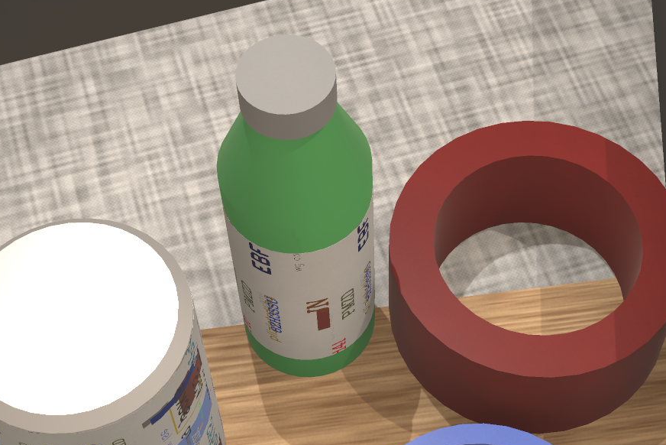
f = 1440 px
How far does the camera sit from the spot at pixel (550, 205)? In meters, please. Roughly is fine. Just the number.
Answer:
0.57
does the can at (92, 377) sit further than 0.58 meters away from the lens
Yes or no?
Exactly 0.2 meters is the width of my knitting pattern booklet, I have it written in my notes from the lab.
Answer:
no
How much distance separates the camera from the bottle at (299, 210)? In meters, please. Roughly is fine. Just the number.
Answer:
0.45
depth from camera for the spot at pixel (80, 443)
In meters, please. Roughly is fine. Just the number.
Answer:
0.43
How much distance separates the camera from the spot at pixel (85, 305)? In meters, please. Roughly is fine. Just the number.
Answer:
0.44
